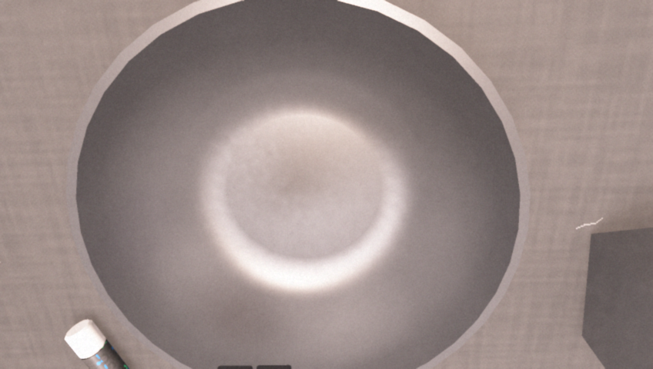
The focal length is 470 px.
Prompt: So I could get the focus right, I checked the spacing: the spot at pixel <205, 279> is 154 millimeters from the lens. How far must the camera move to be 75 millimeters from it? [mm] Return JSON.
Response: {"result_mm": 79}

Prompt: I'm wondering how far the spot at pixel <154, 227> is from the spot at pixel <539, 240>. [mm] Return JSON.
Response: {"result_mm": 125}

